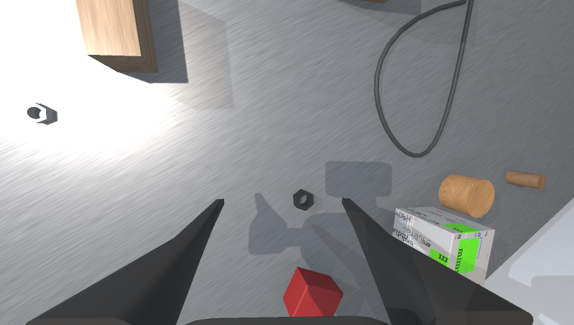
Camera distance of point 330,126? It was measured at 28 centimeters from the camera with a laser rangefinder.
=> 28 centimeters
